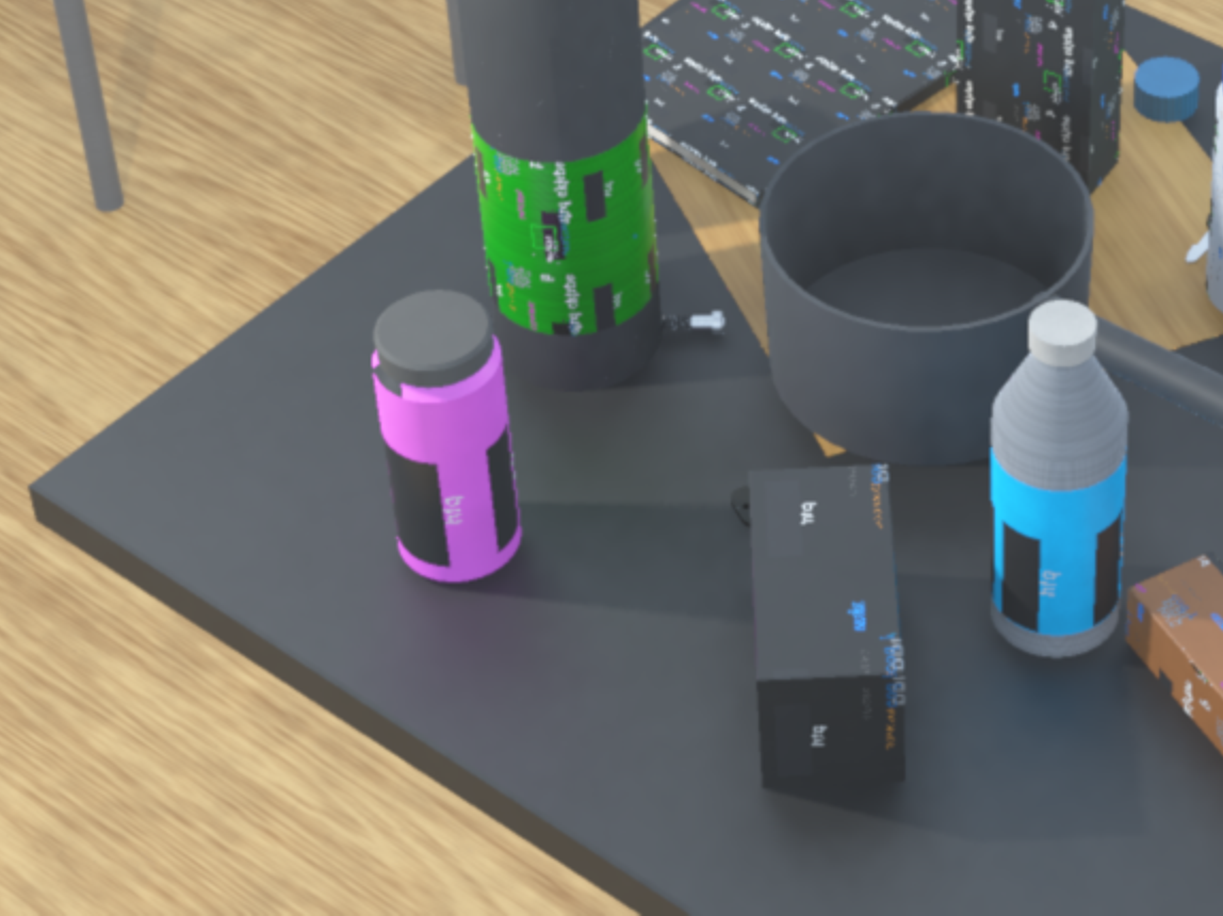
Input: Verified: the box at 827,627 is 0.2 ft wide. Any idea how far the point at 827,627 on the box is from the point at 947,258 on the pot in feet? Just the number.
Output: 1.1
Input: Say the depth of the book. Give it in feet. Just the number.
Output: 6.2
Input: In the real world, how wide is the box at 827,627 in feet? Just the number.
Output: 0.2
